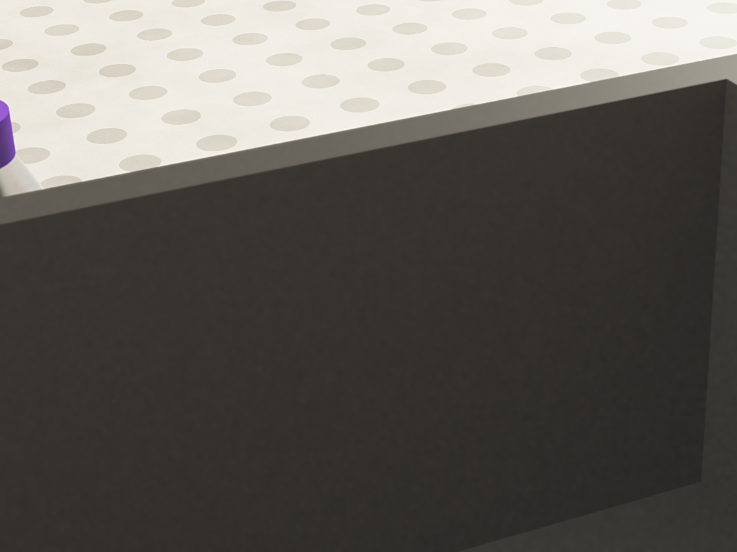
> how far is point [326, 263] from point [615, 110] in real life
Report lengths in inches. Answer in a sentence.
I'd say 3 inches.
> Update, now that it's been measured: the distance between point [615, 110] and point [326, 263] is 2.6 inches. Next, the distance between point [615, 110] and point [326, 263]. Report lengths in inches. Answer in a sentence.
I get 2.6 inches.
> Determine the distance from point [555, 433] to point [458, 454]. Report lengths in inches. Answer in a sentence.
I get 0.9 inches.
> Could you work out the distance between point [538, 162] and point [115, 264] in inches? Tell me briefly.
Straight line: 3.4 inches.
